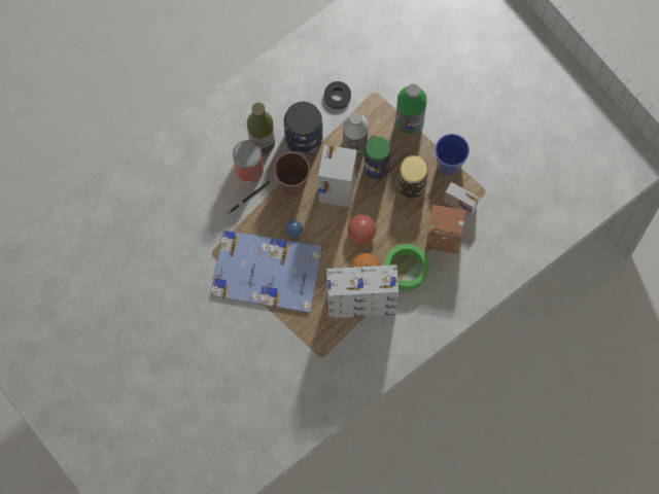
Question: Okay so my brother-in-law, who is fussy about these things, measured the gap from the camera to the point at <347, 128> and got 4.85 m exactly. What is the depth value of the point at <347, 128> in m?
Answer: 4.85 m.

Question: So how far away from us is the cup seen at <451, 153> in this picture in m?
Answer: Around 4.98 m.

